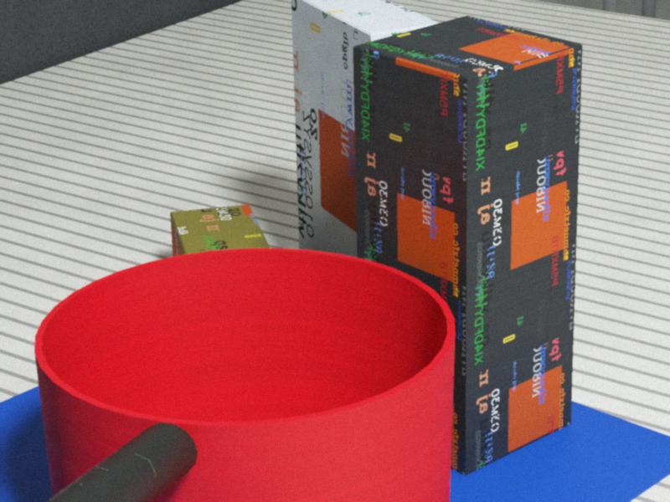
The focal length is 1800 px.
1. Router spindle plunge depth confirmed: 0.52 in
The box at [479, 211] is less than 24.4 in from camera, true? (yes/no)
no
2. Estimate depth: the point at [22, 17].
It's roughly 55 in from the lens.
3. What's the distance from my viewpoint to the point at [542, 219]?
Depth: 31.1 in.
